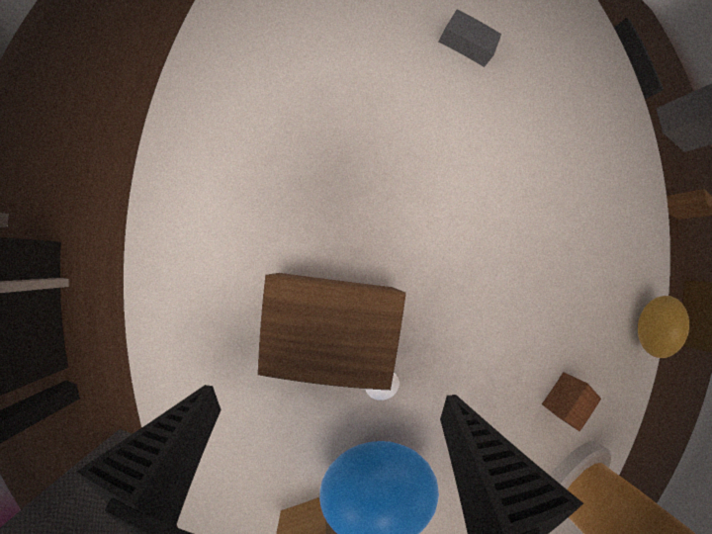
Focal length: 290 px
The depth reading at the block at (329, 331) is 122 millimeters.
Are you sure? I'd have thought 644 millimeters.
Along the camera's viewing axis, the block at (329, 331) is 122 millimeters out.
